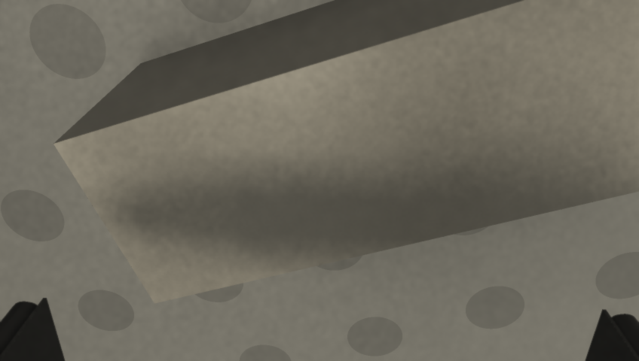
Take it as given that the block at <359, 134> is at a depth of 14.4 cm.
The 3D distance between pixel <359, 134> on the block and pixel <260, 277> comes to 6 cm.
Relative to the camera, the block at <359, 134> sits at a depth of 14.4 cm.
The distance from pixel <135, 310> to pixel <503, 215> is 21.1 cm.
